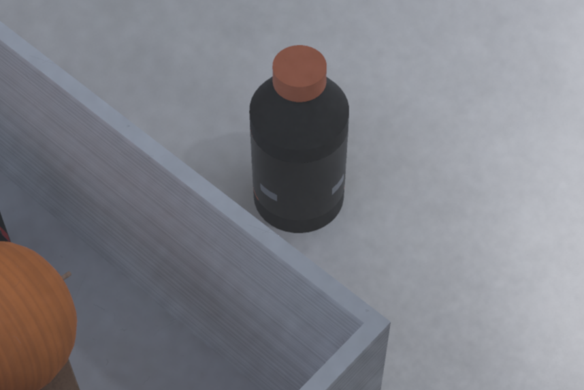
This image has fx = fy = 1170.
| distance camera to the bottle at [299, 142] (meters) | 0.66 |
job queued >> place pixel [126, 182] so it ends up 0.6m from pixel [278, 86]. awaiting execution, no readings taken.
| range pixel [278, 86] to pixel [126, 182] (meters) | 0.1 |
